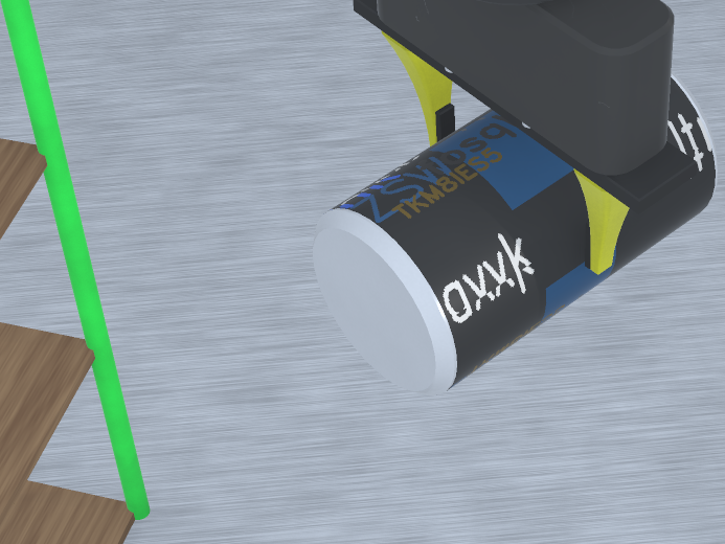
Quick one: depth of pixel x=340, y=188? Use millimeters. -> 1934 millimeters
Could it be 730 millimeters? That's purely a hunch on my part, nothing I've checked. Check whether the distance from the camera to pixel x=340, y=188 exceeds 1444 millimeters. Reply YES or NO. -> YES
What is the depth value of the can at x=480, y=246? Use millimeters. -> 615 millimeters
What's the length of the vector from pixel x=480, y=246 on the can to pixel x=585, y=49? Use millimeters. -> 83 millimeters
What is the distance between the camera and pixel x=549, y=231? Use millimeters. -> 626 millimeters
